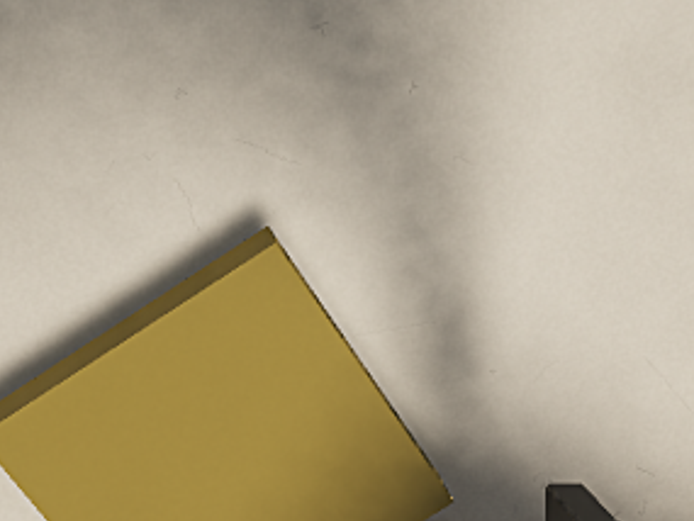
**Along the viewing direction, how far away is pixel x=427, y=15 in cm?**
13.3

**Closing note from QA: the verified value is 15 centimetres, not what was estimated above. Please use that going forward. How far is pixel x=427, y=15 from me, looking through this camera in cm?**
15

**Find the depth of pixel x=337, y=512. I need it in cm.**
16.9

